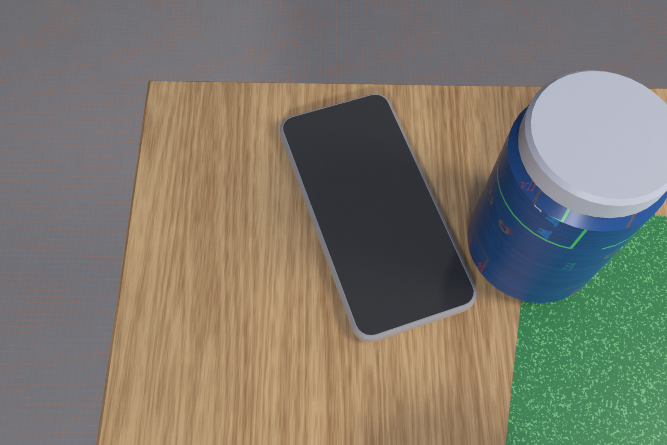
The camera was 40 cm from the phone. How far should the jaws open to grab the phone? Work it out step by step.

Depth: about 40.0 cm (as stated)
Edges: (317, 236), (432, 193)
Size in pixels = sqrt((432 - 317)^2 + (236 - 193)^2) = 123 px
Focal length: about 700 px
Actual size = depth * size in pixels / focal length = 40.0 * 123 / 700 = 7.0 cm
